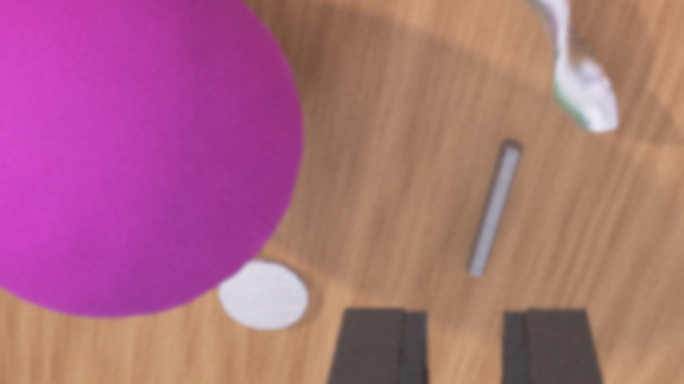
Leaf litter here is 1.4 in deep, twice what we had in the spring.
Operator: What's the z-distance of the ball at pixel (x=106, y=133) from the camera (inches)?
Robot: Around 5 in.
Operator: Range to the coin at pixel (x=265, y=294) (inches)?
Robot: Around 8 in.
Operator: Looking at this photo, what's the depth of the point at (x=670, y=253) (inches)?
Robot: The point at (x=670, y=253) sits about 8 in away.
